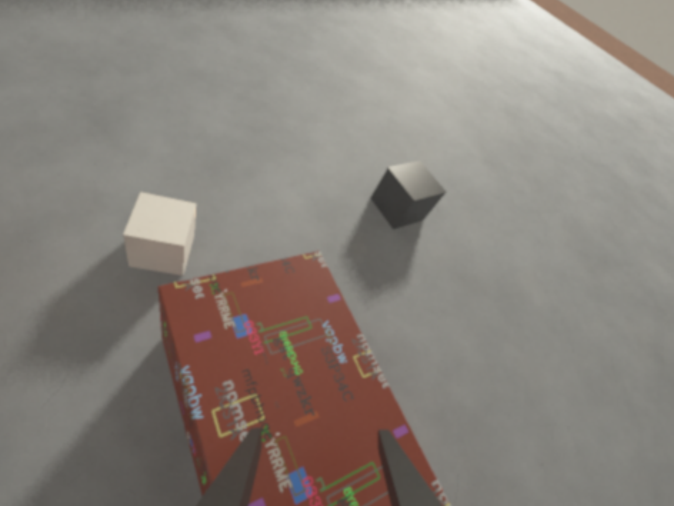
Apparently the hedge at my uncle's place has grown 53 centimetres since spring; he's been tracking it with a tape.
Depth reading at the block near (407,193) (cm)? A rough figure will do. 31 centimetres
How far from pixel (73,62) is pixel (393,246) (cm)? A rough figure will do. 33 centimetres
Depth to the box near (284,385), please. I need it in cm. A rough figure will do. 16 centimetres
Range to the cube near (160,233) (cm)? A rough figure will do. 22 centimetres
